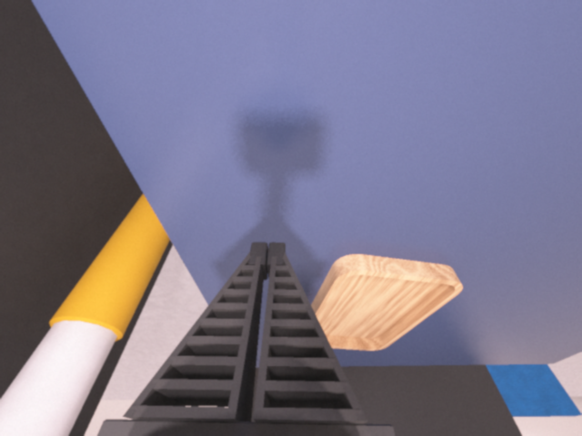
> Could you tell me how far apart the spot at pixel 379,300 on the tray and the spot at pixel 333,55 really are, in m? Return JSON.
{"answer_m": 0.282}
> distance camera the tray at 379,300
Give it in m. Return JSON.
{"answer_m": 0.31}
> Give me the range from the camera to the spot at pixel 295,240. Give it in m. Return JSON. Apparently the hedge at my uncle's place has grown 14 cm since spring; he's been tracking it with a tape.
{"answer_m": 0.234}
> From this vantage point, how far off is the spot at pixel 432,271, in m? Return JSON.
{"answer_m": 0.251}
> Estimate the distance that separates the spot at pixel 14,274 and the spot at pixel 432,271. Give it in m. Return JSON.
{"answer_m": 0.57}
